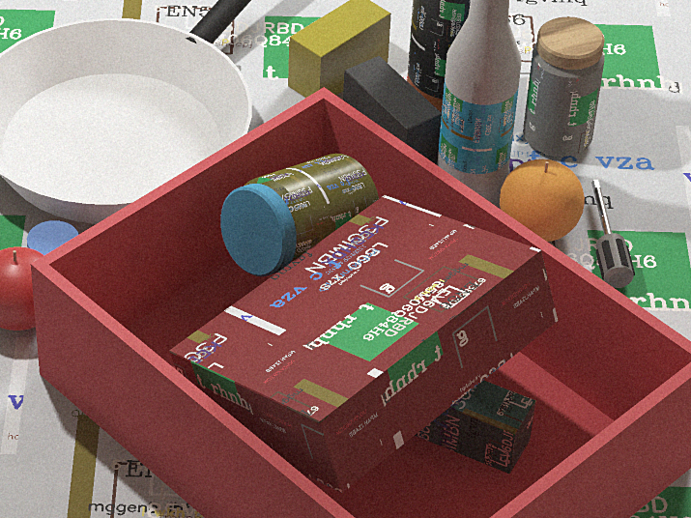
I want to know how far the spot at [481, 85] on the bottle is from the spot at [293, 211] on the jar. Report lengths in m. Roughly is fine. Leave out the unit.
0.2
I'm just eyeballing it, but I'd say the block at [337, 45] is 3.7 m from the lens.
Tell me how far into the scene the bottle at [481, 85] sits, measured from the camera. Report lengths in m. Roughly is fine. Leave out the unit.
1.8
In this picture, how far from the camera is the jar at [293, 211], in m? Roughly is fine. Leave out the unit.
1.7
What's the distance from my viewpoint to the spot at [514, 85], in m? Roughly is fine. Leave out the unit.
1.8
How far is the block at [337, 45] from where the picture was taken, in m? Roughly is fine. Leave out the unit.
2
